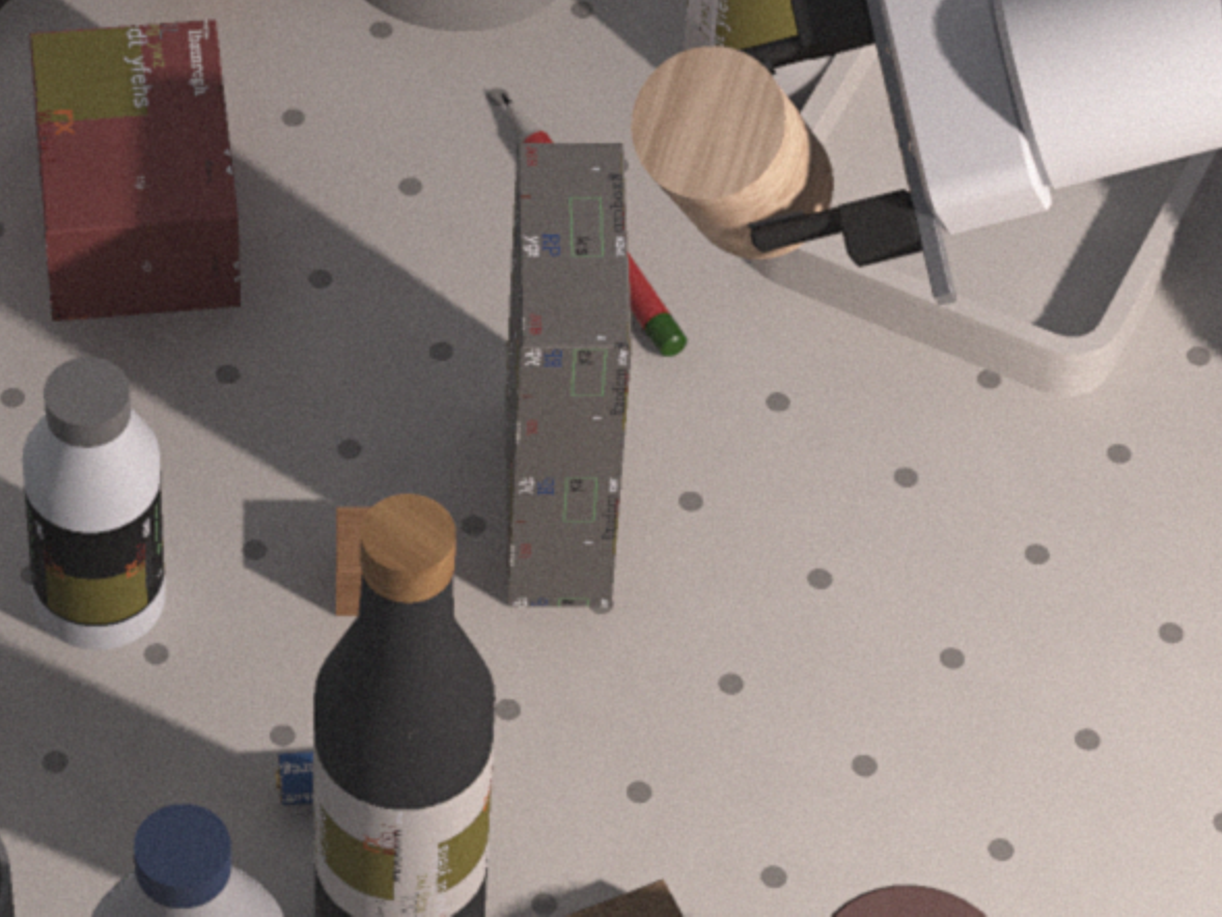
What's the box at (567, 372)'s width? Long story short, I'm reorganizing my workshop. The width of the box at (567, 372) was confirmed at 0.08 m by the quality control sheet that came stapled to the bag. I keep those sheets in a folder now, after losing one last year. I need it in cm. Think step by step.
True span = 8.0 cm (from the question)
No estimate is needed, so the answer is 8.0 cm.
